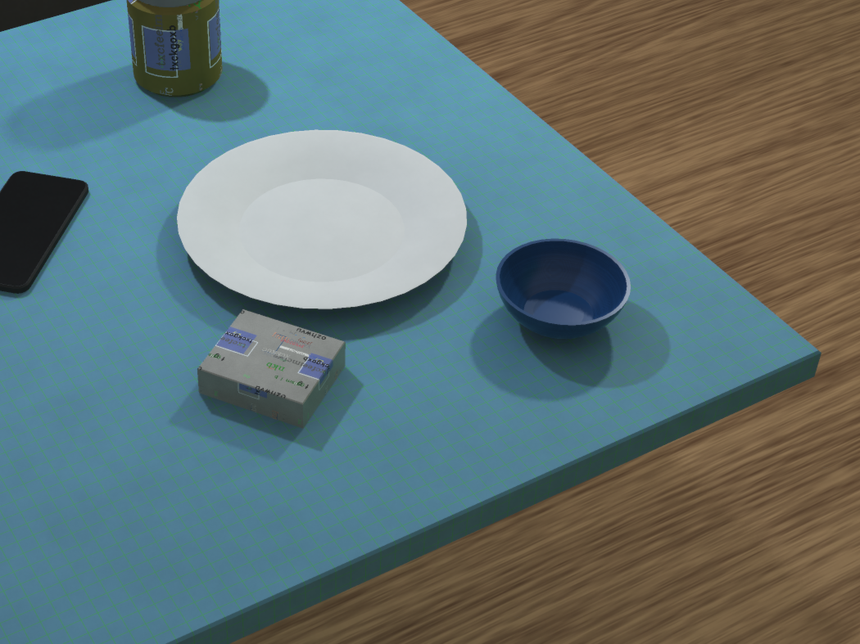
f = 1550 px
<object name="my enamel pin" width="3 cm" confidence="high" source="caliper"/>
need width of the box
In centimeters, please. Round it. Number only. 9
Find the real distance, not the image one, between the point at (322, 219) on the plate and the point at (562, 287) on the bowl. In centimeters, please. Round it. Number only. 22
